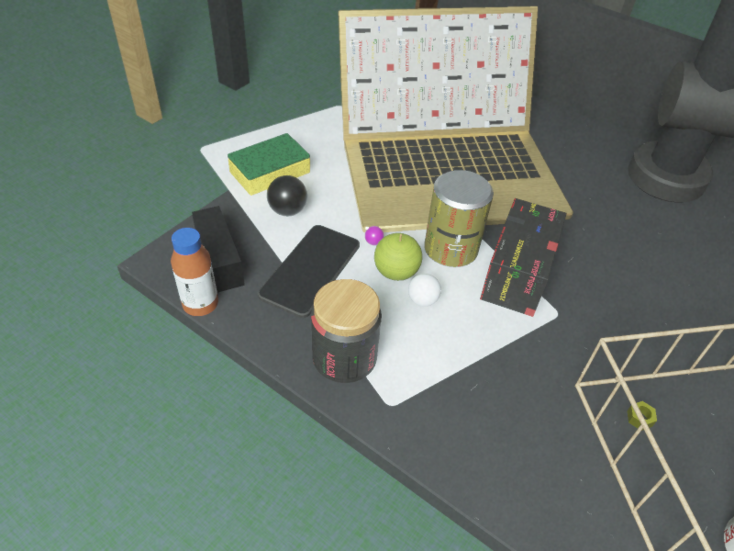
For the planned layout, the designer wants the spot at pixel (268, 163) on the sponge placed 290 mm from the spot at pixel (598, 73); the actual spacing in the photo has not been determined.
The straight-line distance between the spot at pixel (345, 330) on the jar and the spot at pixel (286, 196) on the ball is 280 mm.
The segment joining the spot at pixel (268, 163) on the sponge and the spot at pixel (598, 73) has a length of 586 mm.
